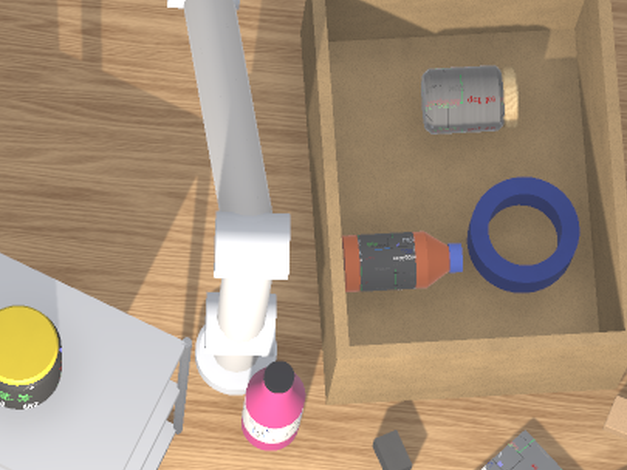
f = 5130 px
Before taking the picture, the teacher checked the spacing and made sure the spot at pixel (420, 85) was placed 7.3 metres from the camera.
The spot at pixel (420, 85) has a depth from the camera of 7.3 metres.
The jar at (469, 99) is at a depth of 7.2 metres.
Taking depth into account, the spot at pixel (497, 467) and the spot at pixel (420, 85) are 0.57 metres apart.
